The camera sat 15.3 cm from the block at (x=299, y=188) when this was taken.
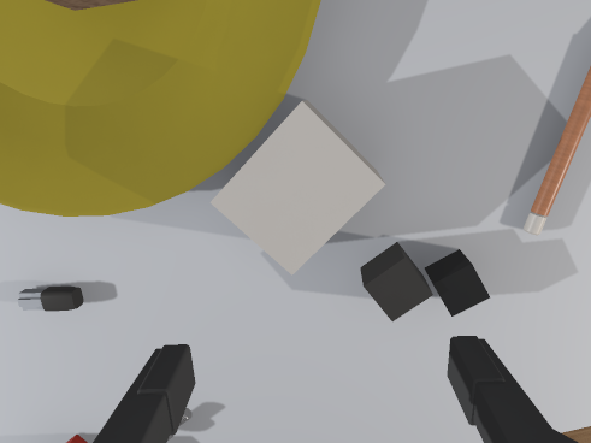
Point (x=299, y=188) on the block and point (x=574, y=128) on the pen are 11.1 cm apart.
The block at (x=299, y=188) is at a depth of 15.3 cm.
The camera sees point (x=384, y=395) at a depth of 21.2 cm.
